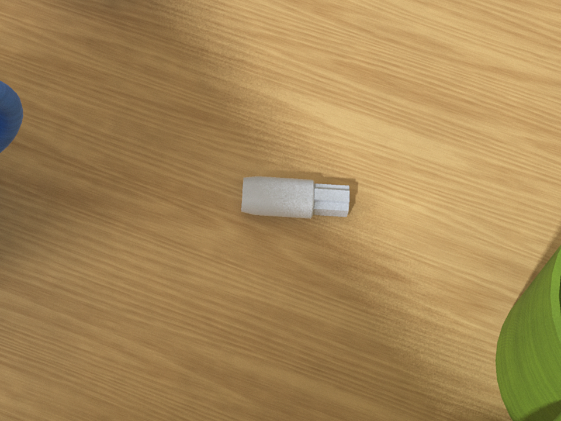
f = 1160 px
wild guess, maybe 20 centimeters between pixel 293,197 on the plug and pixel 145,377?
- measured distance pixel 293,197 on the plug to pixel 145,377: 10 centimeters.
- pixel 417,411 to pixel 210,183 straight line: 13 centimeters.
